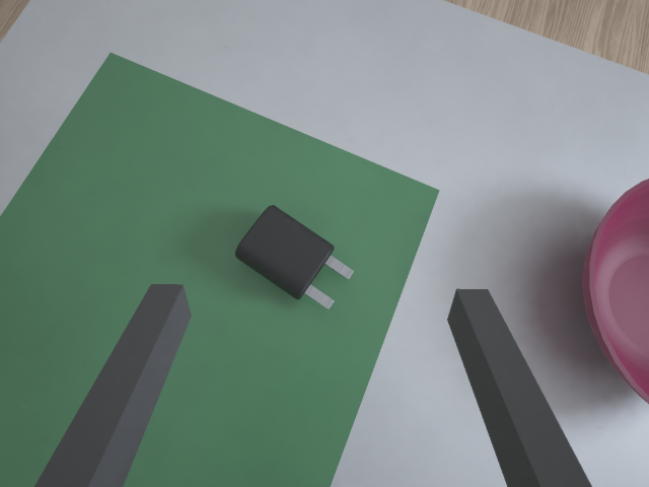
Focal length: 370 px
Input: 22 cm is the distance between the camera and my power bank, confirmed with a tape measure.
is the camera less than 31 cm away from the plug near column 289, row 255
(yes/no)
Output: yes
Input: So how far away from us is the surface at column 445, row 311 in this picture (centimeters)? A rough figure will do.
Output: Its depth is about 24 cm.
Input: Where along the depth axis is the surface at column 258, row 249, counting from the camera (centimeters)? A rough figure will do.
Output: About 22 cm from the camera.
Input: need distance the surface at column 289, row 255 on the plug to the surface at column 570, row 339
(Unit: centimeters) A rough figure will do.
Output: Close to 19 cm.
